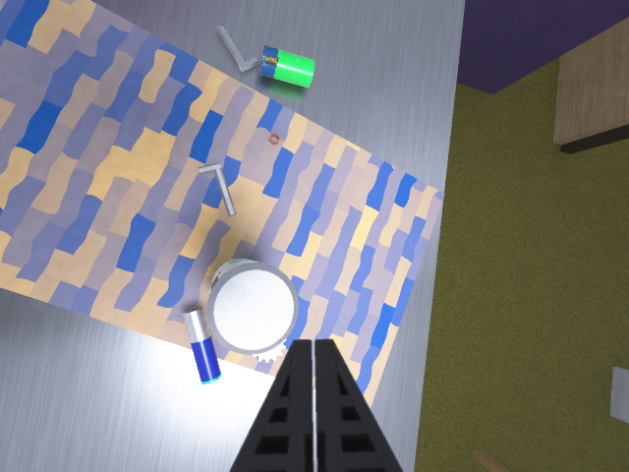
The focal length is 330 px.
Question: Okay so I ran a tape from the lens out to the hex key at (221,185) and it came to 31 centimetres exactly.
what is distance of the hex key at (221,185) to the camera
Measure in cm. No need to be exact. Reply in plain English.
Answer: No need to estimate: it's 31 centimetres.

